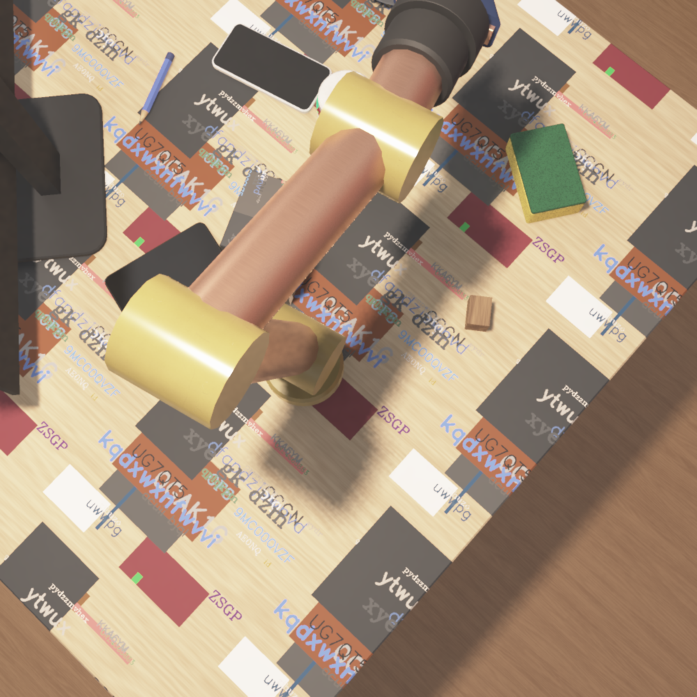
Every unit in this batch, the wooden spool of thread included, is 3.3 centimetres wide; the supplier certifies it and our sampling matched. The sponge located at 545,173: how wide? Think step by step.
Distance ≈ 107.3 cm
Edge pixels: (514, 181), (575, 164)
Apparent span = √((575 - 514)² + (181 - 164)²) = 63 px
Focal length ≈ 870 px
Real span = distance × apparent span / focal length = 107.3 × 63 / 870 = 7.8 cm
